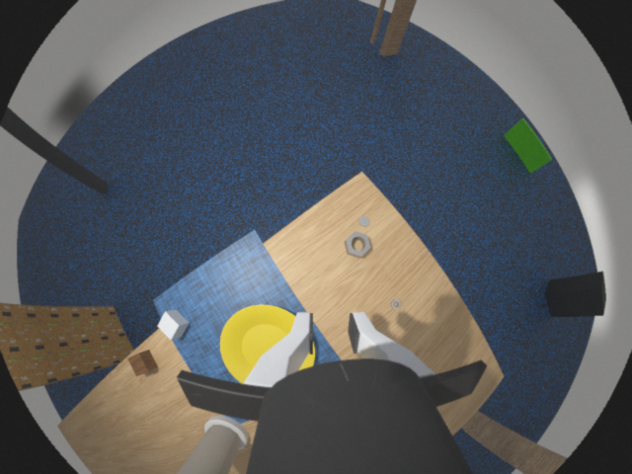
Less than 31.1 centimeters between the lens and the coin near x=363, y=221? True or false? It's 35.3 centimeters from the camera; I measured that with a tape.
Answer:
false
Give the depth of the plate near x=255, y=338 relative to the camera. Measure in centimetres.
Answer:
29.9 centimeters
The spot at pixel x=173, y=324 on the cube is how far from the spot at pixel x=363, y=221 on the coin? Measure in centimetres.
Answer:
36.9 centimeters
